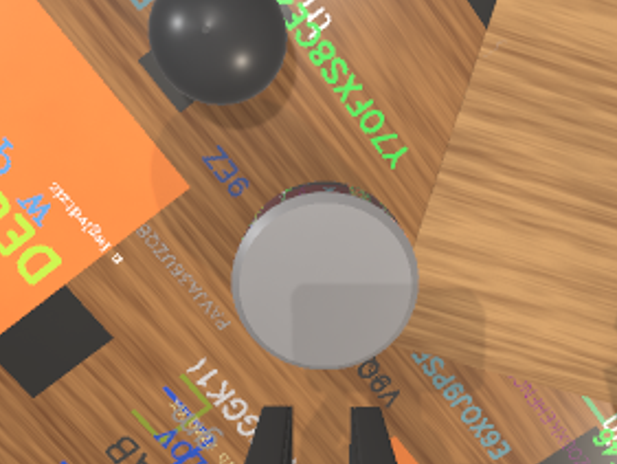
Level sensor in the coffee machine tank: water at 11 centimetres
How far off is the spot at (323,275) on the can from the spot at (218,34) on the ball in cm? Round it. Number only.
11
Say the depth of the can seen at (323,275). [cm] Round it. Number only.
24
